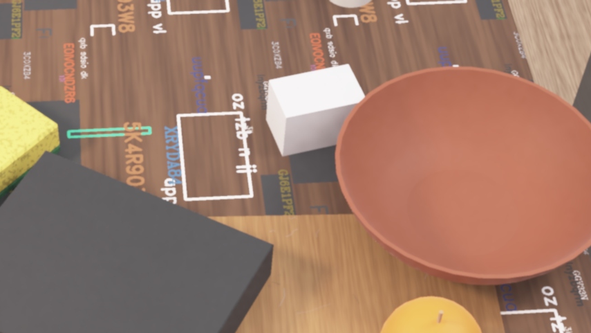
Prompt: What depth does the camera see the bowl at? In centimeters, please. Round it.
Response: ~92 centimetres

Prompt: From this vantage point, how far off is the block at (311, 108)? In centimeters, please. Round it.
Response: ~91 centimetres

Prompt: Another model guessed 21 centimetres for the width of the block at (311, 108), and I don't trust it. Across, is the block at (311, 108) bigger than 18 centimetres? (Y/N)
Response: N

